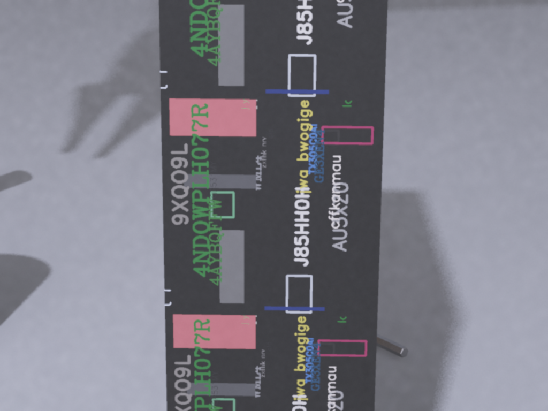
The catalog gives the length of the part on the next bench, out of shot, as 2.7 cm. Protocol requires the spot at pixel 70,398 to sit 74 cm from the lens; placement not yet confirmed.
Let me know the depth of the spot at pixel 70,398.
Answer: roughly 58.1 cm
